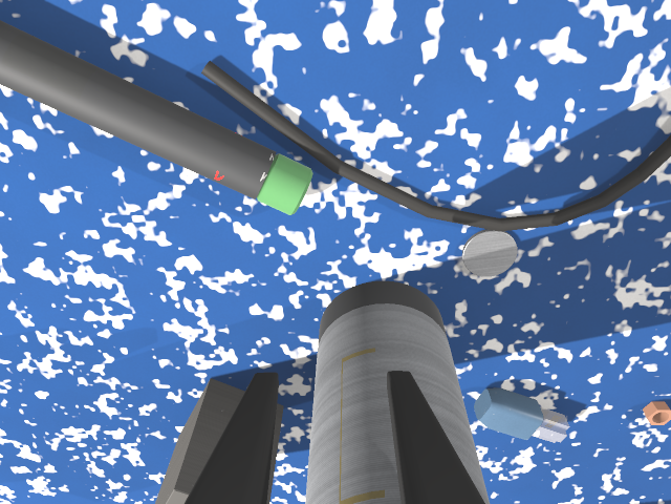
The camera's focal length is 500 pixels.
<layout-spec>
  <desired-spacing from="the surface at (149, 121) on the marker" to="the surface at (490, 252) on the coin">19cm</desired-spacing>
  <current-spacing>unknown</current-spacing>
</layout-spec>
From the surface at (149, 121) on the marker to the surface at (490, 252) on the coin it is 12cm.
